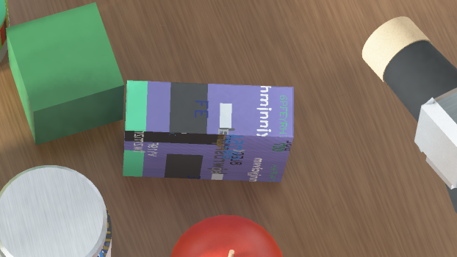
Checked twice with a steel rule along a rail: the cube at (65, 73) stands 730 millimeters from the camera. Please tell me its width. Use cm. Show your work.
Depth ≈ 73.0 cm (given)
Endpoints: (17, 87), (115, 58)
Size in pixels = √((115 − 17)² + (87 − 58)²) = 102 px
Focal length ≈ 1870 px
Actual size = depth × size in pixels ÷ focal length = 73.0 × 102 ÷ 1870 = 4.0 cm
